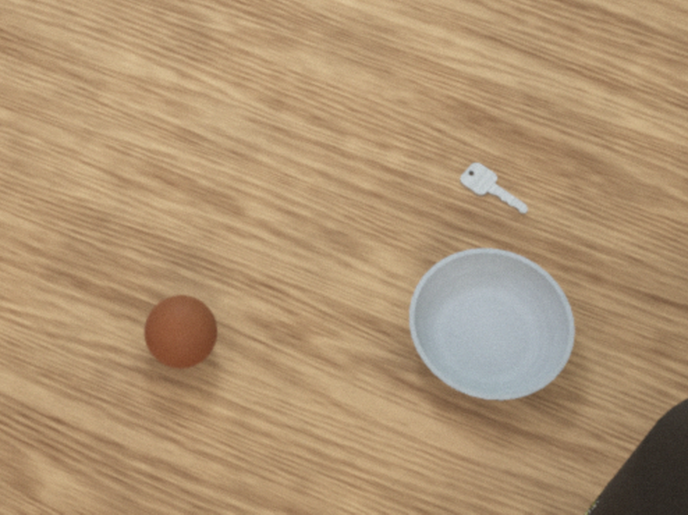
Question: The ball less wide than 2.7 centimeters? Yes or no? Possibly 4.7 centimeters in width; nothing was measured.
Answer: no

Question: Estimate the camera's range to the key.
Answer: ~80.2 centimeters

